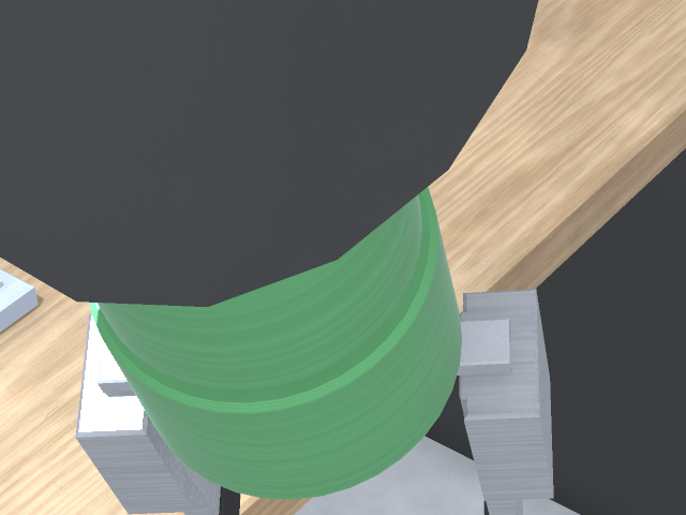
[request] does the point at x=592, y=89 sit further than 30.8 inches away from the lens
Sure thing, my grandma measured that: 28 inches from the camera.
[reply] no
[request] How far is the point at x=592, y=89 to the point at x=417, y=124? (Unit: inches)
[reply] approximately 19.7 inches
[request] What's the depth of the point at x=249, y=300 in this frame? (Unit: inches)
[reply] approximately 10.6 inches
